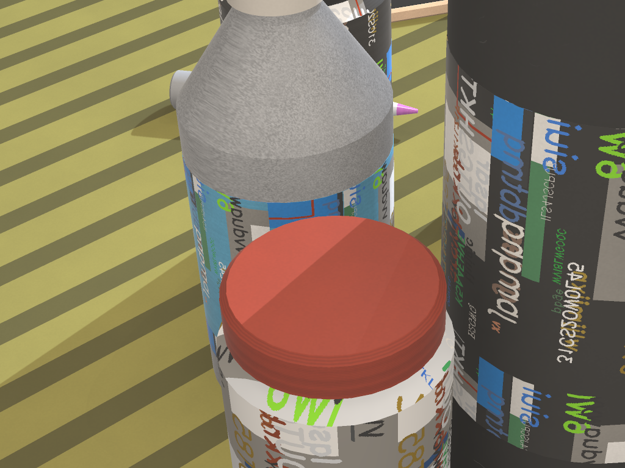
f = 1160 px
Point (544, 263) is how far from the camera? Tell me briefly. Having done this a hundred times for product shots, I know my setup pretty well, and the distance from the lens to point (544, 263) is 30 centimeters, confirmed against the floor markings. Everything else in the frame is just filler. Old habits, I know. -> From what you told me, 30 centimeters.
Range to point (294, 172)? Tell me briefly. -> 34.5 centimeters.
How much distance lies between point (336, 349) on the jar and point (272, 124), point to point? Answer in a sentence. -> I get 8.5 centimeters.
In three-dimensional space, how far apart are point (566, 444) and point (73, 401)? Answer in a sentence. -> I get 18.4 centimeters.
